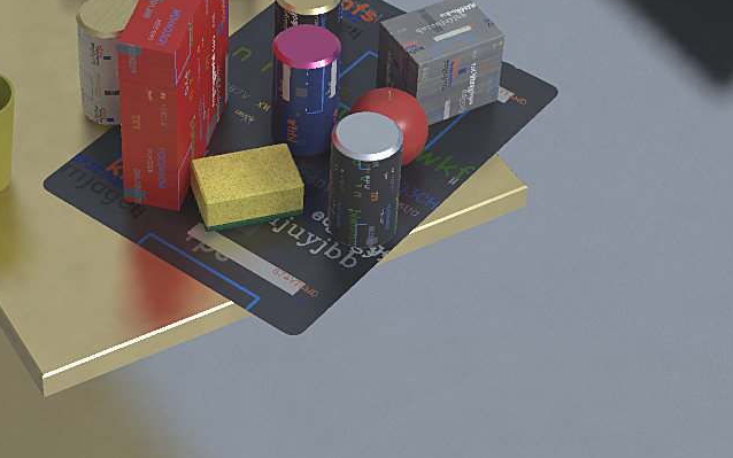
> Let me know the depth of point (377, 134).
1.96 m
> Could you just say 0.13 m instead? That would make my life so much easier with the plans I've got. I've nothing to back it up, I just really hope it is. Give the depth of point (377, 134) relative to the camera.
1.96 m
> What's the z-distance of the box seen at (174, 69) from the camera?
1.92 m
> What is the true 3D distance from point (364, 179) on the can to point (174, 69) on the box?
0.2 m
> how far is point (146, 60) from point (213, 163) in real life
0.16 m
